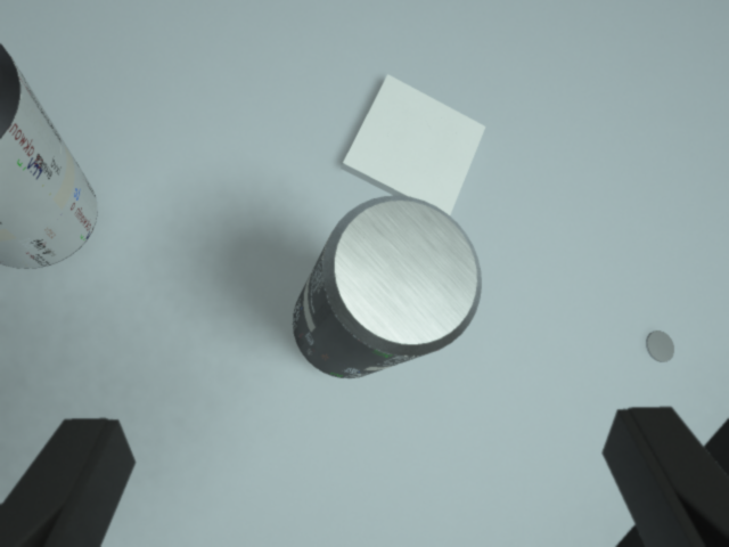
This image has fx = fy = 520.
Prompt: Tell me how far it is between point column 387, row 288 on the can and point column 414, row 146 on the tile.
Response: ~18 cm

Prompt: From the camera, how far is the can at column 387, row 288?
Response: The camera is 19.9 cm from the can at column 387, row 288.

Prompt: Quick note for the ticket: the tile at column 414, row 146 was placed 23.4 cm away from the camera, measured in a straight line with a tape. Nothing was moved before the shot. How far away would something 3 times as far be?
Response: It works out to 70.2 cm.

